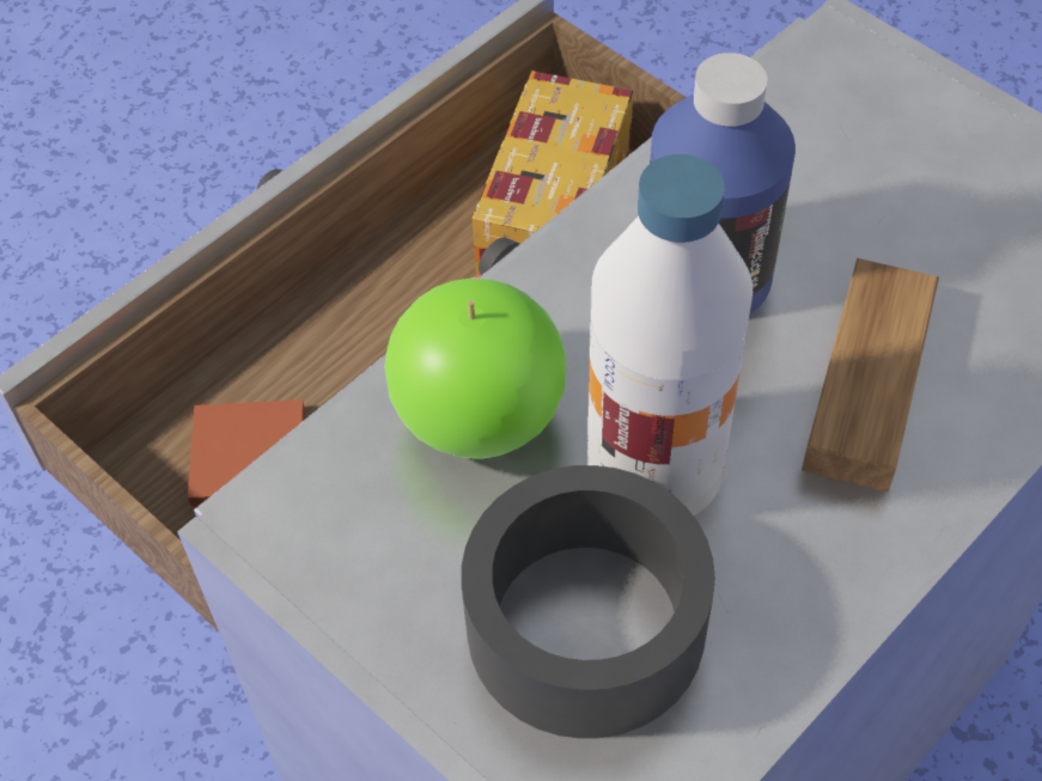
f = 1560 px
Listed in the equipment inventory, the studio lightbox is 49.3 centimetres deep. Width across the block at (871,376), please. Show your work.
Depth ≈ 70.1 cm
Endpoints: (830, 363), (914, 385)
Apparent size = √((914 - 830)² + (385 - 363)²) = 87 px
Real size = depth × apparent size / focal length = 70.1 × 87 / 1560 = 3.9 cm
